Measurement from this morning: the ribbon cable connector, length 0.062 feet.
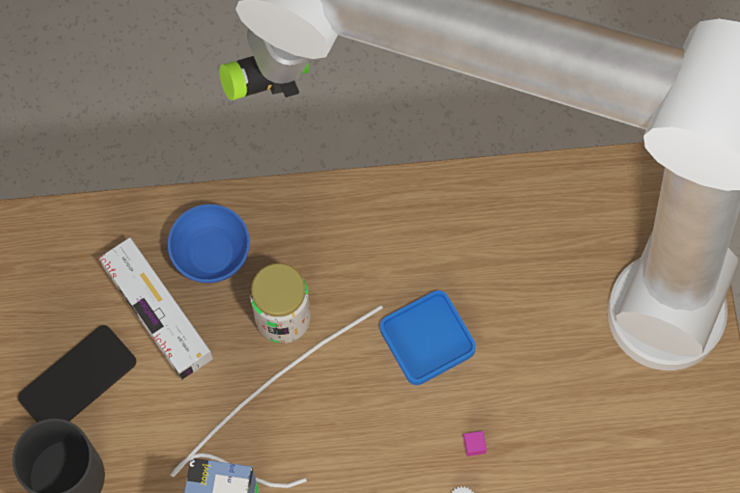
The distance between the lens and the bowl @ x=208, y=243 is 7.5 feet.
